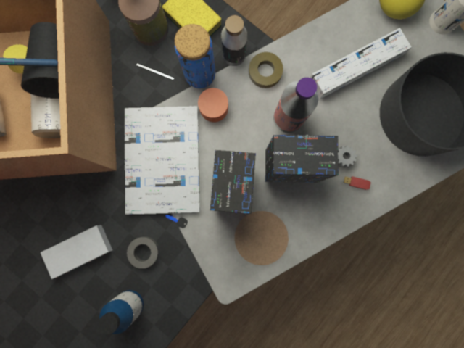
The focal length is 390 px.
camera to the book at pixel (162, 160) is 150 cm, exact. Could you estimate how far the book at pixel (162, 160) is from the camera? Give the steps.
Depth = 150.0 cm (given)
Answer: 150.0 cm
